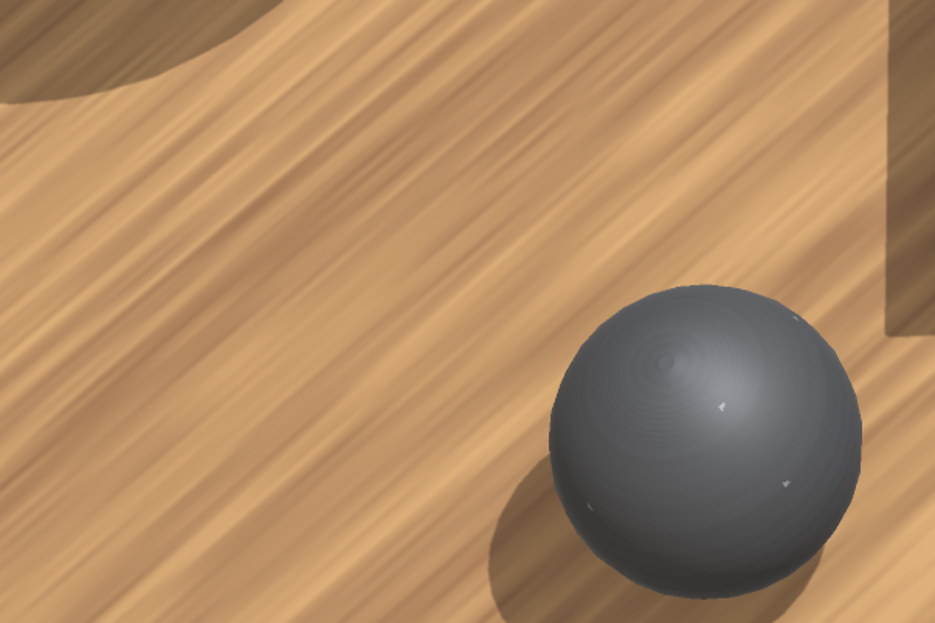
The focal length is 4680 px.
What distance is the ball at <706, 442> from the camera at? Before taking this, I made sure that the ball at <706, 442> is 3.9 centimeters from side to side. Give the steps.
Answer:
Real size ~ 3.9 cm (as stated)
Endpoints: (549, 441), (861, 441)
Size in the image = 861 - 549 = 312 px
Depth = focal length * real size / size in the image = 4680 * 3.9 / 312 = 58.5 cm
